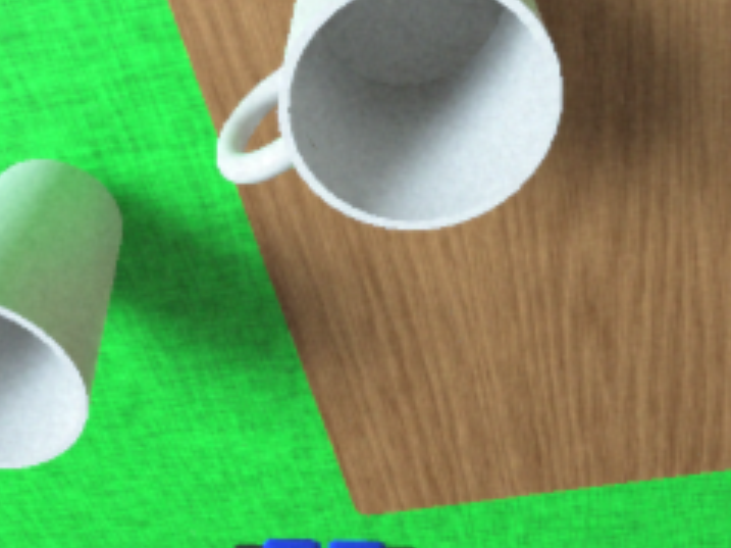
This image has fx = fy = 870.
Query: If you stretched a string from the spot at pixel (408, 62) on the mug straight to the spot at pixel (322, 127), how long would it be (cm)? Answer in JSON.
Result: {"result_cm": 7.2}
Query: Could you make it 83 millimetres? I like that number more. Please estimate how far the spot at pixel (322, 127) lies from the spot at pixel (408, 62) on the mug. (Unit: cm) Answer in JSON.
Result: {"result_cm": 7.2}
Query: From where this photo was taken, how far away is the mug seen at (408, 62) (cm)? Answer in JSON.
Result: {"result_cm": 34.5}
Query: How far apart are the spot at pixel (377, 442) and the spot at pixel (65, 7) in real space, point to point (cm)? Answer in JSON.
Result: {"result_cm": 27}
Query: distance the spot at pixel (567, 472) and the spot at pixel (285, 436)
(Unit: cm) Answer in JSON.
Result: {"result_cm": 15.8}
